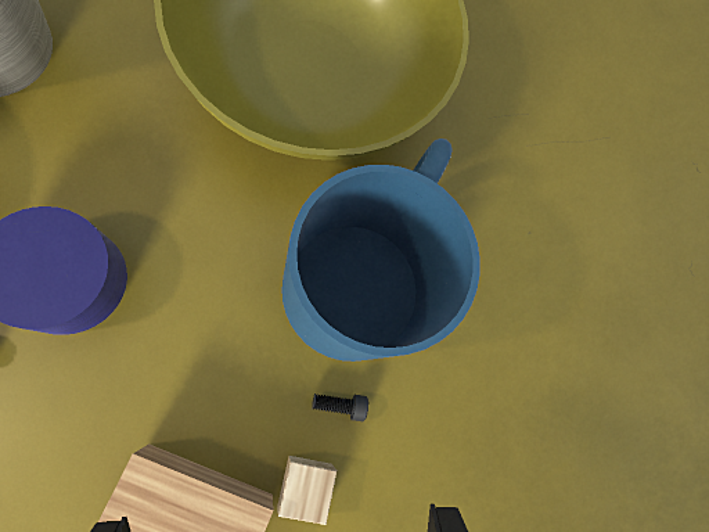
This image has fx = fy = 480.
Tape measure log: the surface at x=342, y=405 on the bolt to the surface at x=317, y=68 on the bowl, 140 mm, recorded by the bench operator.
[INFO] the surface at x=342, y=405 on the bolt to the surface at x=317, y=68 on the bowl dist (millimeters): 140
